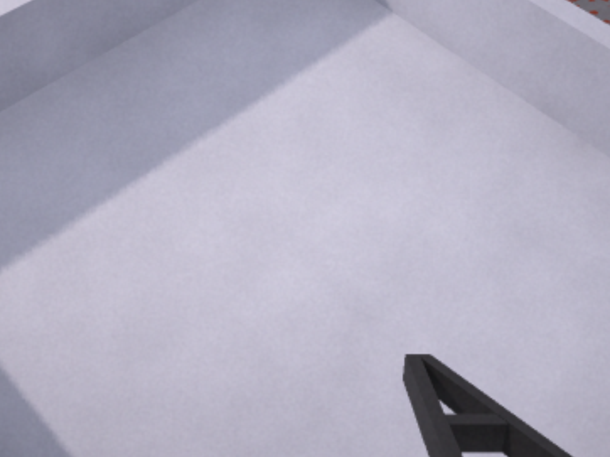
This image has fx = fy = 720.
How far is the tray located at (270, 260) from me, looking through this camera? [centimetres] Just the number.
18.3
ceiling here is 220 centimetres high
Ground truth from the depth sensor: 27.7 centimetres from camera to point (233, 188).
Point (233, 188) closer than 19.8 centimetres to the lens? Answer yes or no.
No
